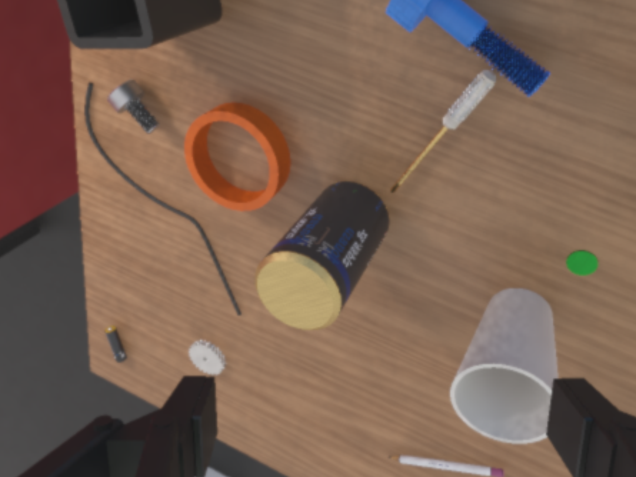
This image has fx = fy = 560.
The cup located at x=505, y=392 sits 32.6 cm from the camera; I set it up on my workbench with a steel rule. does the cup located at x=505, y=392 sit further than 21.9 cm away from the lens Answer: Yes
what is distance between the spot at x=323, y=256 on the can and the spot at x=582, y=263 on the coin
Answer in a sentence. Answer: The vector from the spot at x=323, y=256 on the can to the spot at x=582, y=263 on the coin has a length of 15.1 cm.
